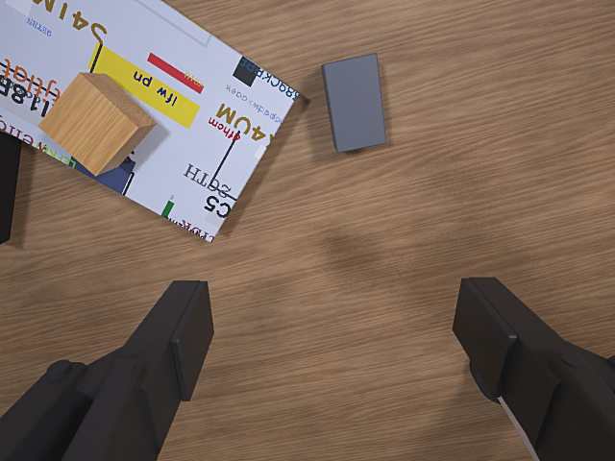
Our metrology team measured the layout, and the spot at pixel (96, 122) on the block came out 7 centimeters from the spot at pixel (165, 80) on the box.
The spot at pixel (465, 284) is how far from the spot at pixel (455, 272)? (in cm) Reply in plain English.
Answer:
It comes to 29.2 centimetres.
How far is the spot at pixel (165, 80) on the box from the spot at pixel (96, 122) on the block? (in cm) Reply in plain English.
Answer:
I'll go with the given 7 centimetres.
